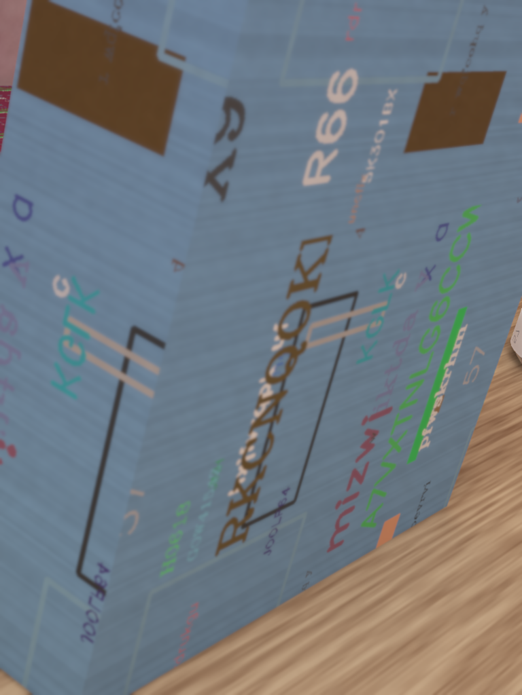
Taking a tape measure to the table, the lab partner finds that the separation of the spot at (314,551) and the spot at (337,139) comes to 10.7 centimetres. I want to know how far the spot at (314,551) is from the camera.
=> approximately 28.3 centimetres
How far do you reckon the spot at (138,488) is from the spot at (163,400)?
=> approximately 1.7 centimetres
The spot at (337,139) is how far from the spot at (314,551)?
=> 10.7 centimetres
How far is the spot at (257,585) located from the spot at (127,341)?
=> approximately 8.4 centimetres
